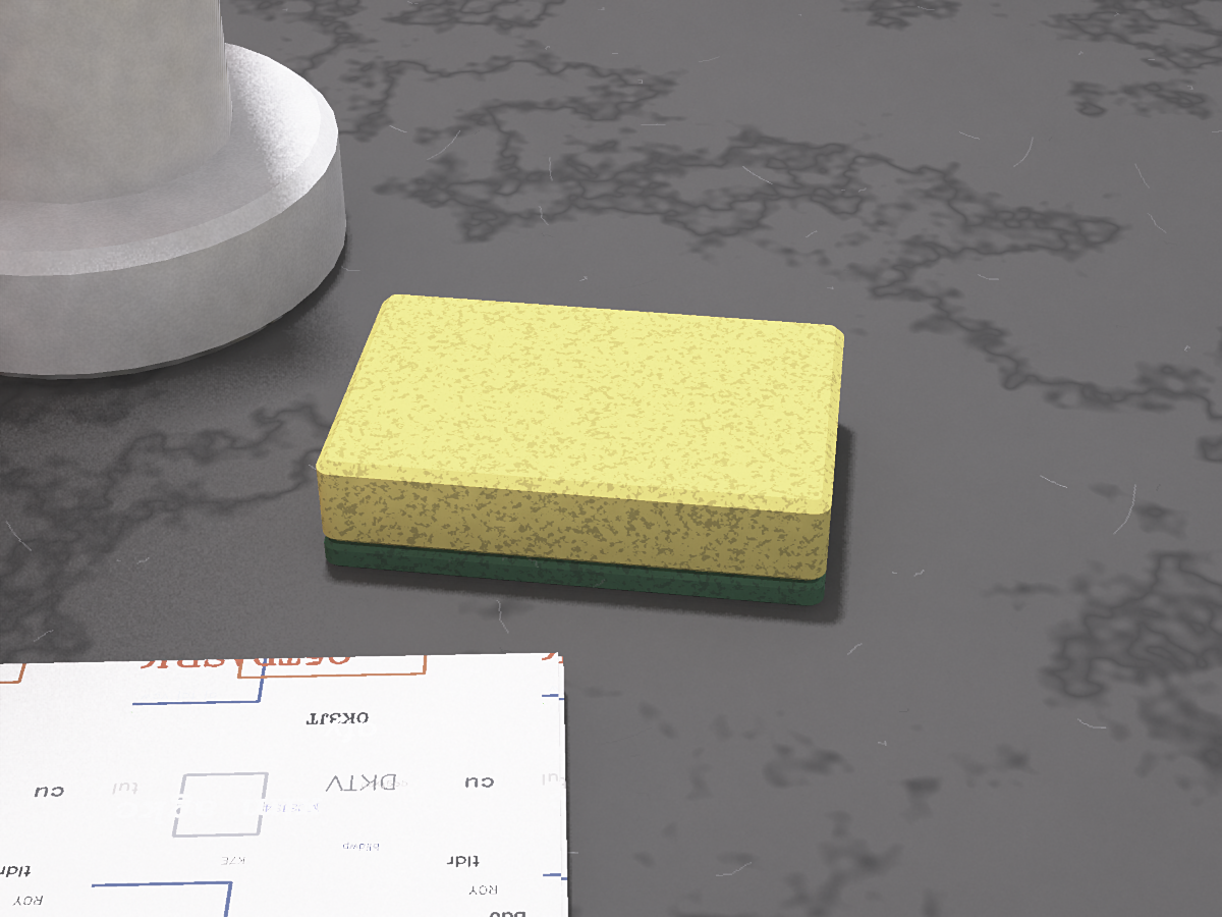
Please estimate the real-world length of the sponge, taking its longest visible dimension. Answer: Maybe 10.3 cm.
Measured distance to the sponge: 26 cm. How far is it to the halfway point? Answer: It works out to 13 cm.
